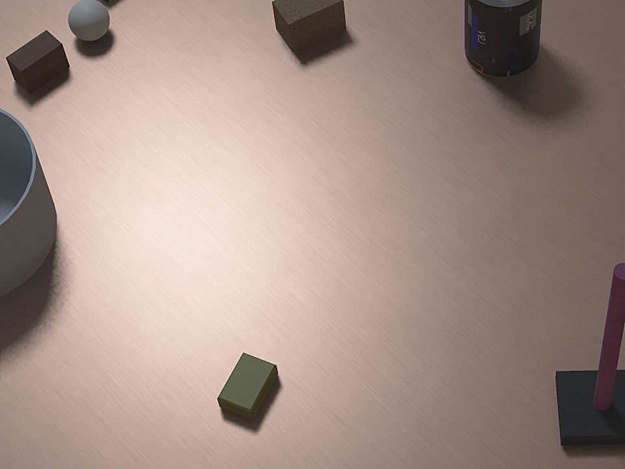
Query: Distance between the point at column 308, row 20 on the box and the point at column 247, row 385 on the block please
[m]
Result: Around 0.41m.
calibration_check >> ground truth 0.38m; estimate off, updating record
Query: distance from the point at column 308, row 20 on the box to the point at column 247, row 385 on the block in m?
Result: 0.38m
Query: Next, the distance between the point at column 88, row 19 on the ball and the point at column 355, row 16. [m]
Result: It comes to 0.26m.
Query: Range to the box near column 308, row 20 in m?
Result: 1.39m.
